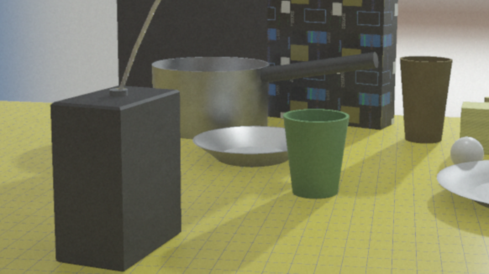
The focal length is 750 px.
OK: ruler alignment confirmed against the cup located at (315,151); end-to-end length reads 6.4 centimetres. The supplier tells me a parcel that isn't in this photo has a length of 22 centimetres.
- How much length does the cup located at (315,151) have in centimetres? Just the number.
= 6.4
